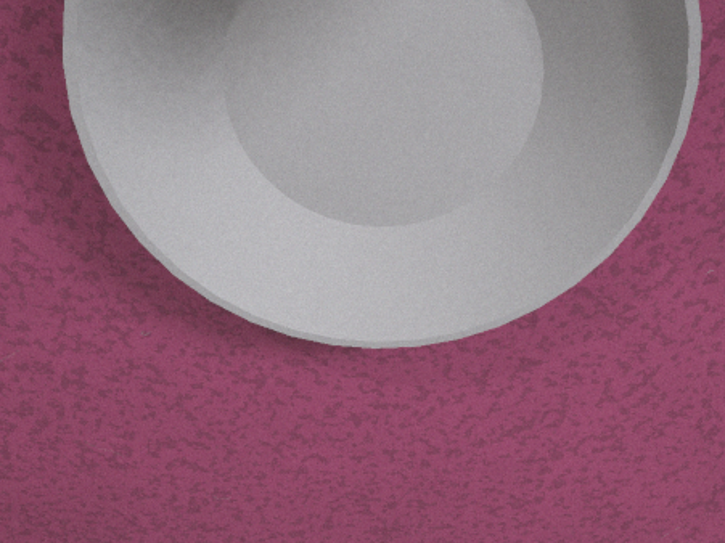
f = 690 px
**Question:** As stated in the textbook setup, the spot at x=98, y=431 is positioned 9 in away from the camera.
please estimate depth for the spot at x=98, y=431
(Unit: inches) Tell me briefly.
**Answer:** In camera coordinates, the spot at x=98, y=431 has a depth of 9 in.

